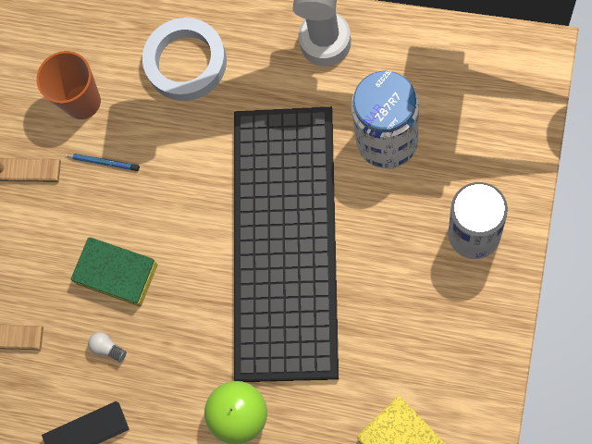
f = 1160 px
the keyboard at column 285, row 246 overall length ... 0.4 metres.
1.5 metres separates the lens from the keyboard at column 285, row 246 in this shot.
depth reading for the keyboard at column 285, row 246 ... 1.5 metres.
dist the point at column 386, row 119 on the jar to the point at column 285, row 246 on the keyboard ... 0.2 metres.
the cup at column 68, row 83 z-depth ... 1.6 metres.
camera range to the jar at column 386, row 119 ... 1.4 metres.
